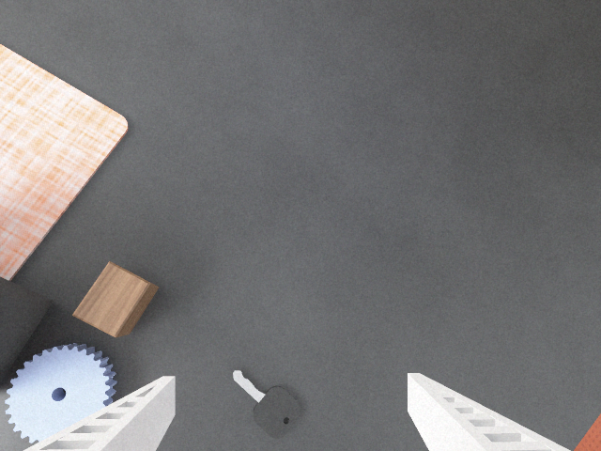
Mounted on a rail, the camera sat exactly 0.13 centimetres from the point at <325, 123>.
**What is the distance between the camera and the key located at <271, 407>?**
approx. 24.1 centimetres

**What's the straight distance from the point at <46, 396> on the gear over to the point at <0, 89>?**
approx. 19.5 centimetres

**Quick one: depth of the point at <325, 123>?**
Roughly 29.8 centimetres. The 0.13 centimetres figure must have the wrong number or unit.

